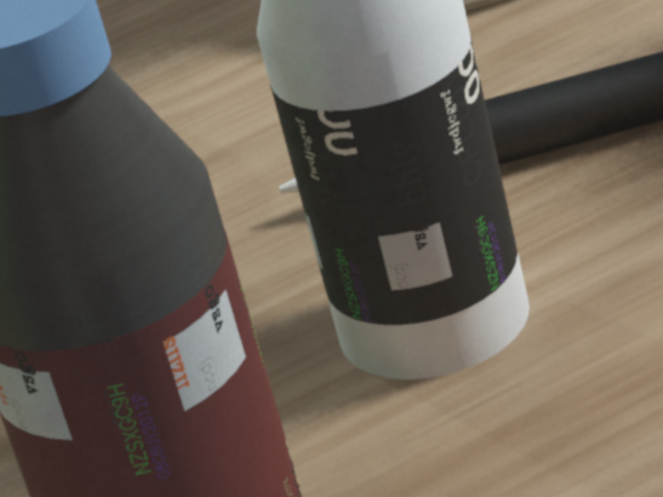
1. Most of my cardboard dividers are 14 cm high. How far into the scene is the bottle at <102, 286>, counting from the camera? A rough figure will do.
44 cm
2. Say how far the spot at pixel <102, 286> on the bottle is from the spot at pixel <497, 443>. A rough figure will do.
13 cm
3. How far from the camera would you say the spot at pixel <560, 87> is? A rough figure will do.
62 cm
